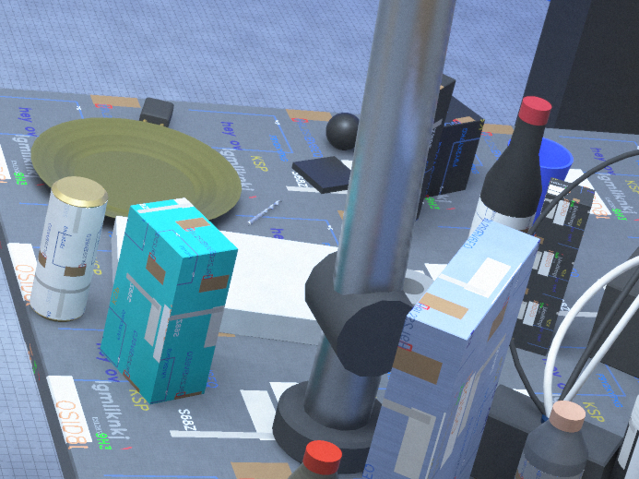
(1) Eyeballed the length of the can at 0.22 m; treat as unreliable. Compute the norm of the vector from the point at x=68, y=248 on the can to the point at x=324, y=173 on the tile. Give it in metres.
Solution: 0.48
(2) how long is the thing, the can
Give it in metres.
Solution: 0.14
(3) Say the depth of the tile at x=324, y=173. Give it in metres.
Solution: 2.73
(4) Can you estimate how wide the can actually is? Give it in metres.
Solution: 0.05
